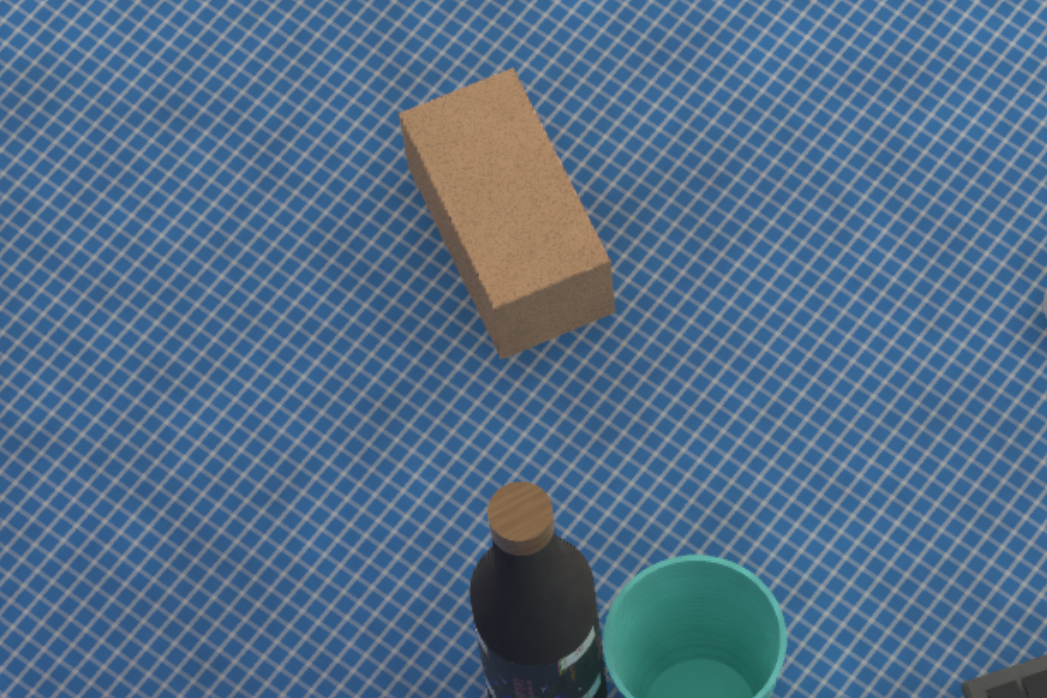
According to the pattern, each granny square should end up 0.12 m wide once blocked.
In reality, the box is 0.07 m wide.
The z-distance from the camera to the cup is 2.16 m.
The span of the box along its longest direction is 0.14 m.
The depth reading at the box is 2.21 m.
